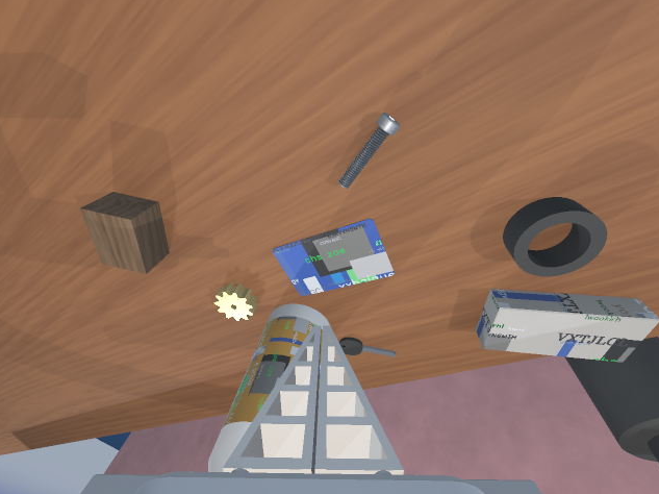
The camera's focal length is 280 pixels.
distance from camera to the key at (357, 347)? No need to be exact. 27 cm
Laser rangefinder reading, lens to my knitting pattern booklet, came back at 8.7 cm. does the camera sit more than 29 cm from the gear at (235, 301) no
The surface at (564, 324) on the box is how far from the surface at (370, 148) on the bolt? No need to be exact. 18 cm
